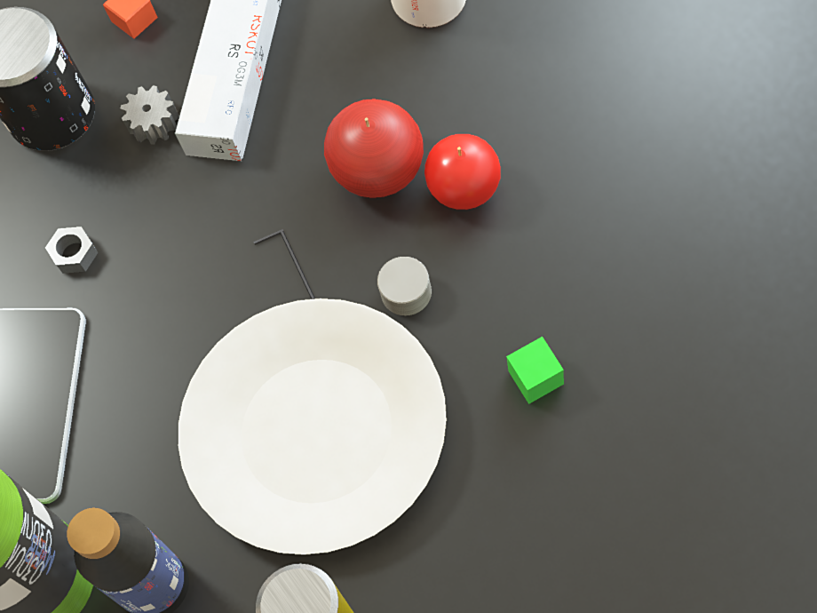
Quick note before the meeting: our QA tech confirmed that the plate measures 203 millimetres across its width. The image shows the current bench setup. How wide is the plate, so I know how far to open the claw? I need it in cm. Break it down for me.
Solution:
Physical span ≈ 20.3 cm (as stated)
There's nothing to calculate: the width is 20.3 cm.
